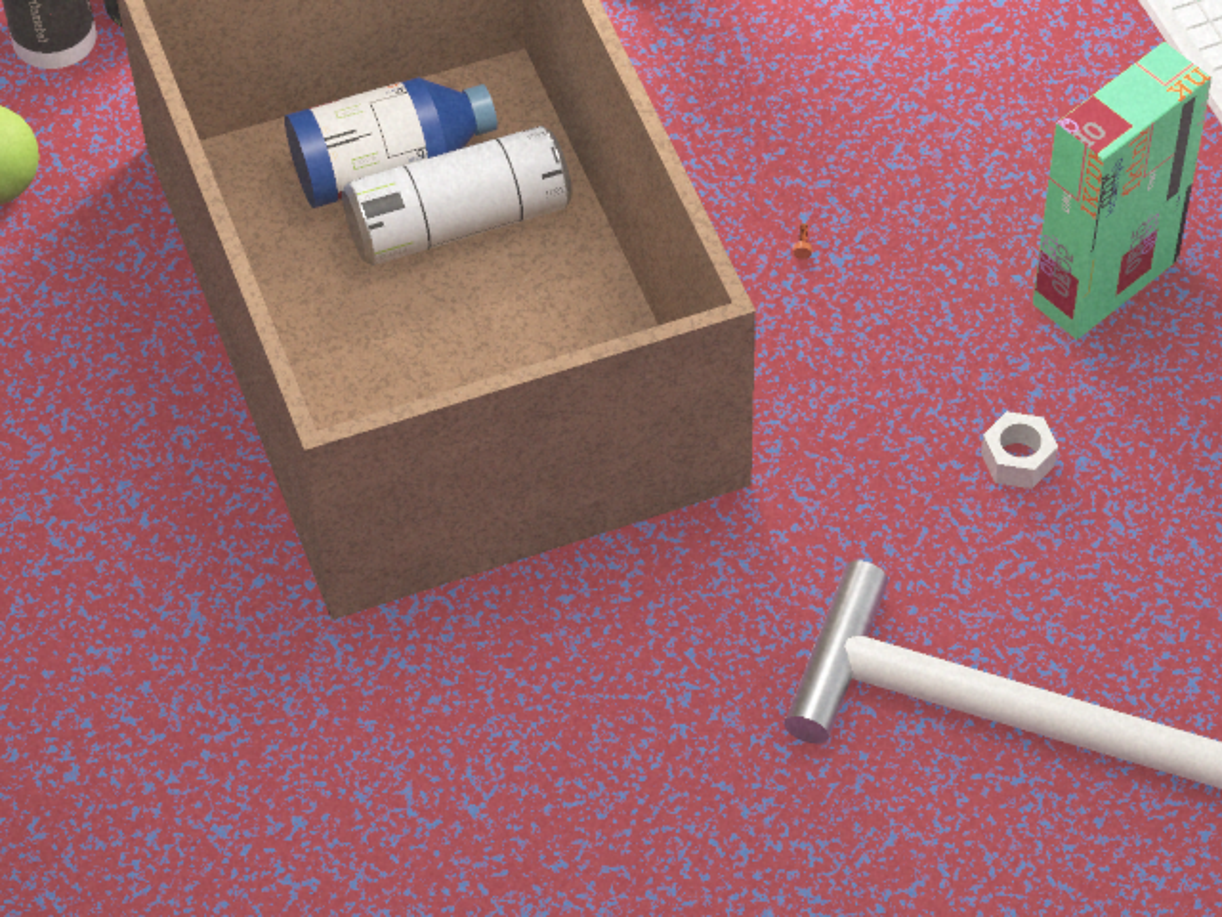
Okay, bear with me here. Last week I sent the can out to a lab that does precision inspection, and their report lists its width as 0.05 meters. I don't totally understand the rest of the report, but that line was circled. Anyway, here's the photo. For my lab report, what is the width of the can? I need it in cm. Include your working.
Physical size ≈ 5.0 cm (your figure)
There's nothing to calculate: the width is 5.0 cm.
